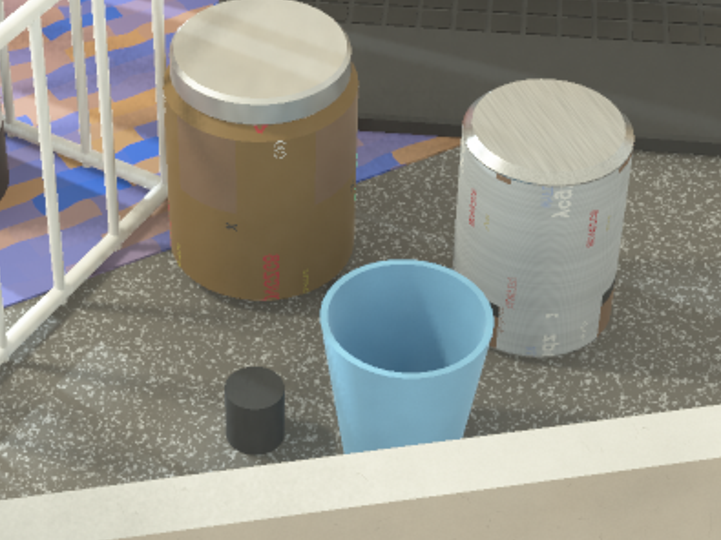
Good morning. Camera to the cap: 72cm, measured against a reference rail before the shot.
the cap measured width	2cm
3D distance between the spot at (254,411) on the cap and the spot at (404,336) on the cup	6cm
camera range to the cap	72cm
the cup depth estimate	73cm
